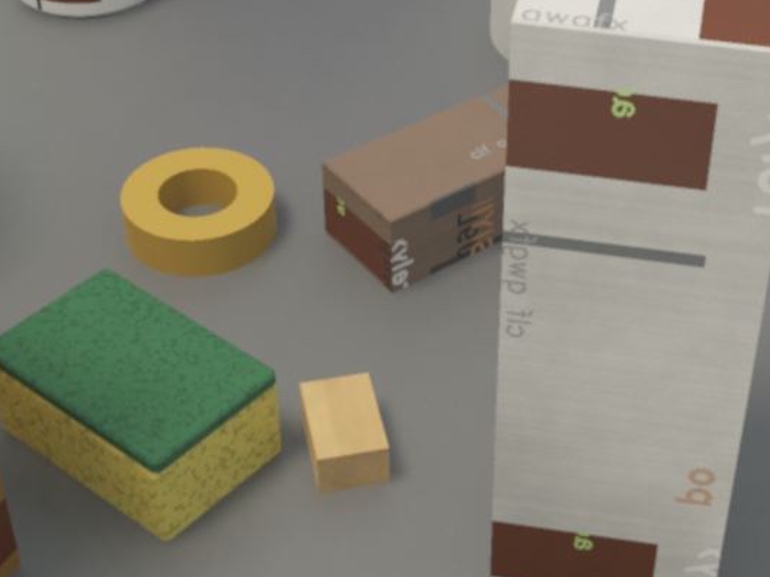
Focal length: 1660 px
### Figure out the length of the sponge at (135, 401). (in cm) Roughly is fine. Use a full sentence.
The overall length of the sponge at (135, 401) works out to 10 cm.

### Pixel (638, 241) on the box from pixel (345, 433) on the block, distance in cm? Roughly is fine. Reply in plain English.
Straight-line distance, pixel (638, 241) on the box to pixel (345, 433) on the block: 17 cm.

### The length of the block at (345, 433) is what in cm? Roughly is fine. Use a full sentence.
The overall length of the block at (345, 433) works out to 4 cm.

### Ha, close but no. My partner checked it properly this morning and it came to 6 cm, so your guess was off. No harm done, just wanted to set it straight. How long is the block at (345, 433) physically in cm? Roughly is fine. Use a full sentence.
The longest visible dimension of the block at (345, 433) is 6 cm.

